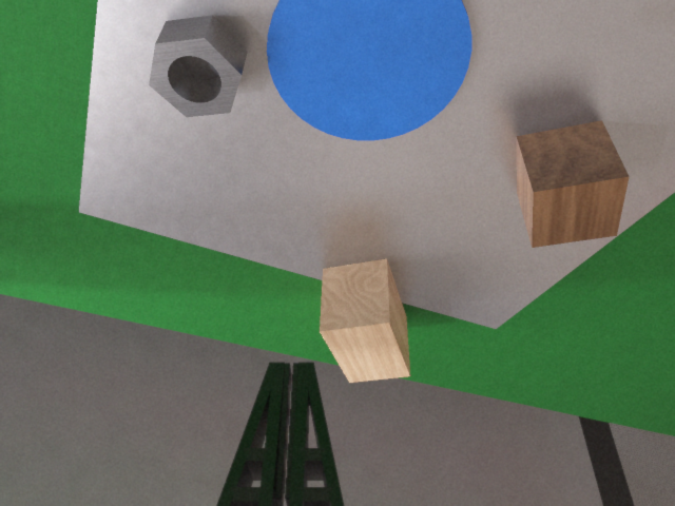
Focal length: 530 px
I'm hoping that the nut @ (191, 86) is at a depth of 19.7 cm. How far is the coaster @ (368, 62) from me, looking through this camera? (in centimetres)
25.2 cm.
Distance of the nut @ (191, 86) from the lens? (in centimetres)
25.8 cm.
